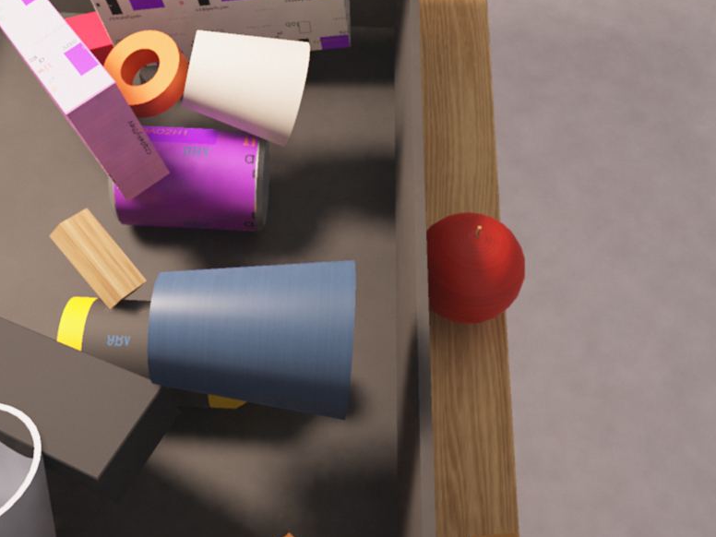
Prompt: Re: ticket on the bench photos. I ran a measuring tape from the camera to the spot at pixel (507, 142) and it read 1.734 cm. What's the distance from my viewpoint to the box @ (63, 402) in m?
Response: 0.456 metres.

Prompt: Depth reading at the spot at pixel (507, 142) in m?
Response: That 1.734 cm doesn't fit this picture. I'd estimate 1.734 metres.

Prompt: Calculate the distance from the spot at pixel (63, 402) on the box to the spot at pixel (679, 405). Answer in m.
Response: 1.184 metres.

